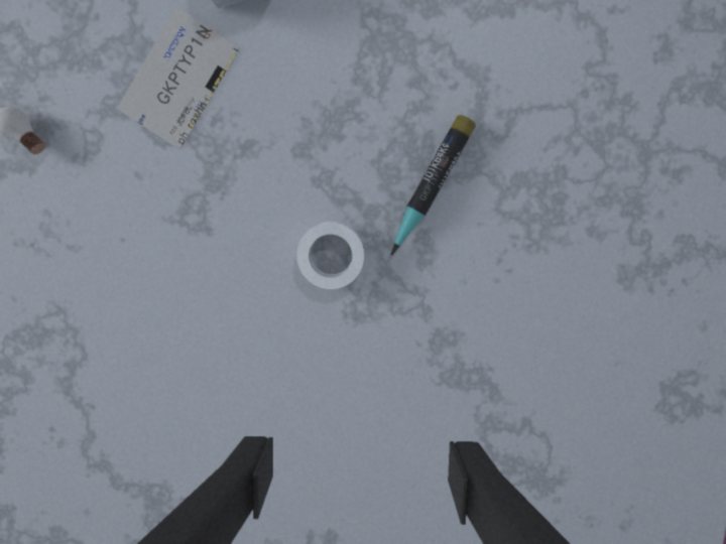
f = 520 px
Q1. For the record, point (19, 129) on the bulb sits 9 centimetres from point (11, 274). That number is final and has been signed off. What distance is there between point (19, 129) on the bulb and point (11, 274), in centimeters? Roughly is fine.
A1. 9 centimetres.

